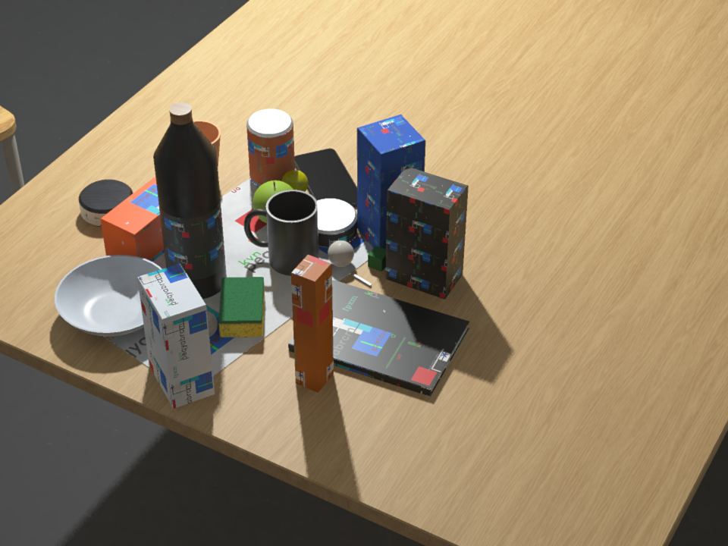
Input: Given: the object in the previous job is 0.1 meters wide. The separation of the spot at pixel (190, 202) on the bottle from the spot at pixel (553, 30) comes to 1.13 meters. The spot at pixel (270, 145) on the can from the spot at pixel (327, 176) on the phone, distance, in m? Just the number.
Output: 0.14
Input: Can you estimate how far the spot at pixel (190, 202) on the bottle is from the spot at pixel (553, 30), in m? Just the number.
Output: 1.13
